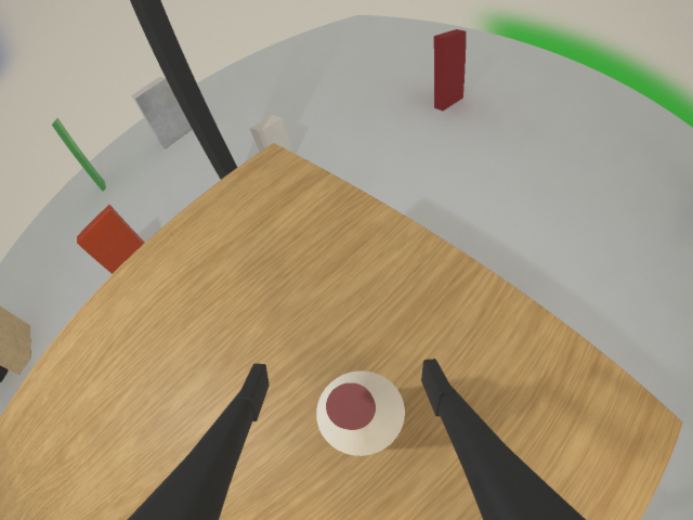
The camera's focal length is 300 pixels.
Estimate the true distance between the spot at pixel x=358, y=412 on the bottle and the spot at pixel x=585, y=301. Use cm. Approx. 132.5 cm.
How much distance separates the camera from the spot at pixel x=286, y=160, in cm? Approx. 61.1 cm.
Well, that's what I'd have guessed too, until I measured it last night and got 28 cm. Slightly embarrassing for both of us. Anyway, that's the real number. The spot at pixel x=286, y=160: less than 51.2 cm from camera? Yep.
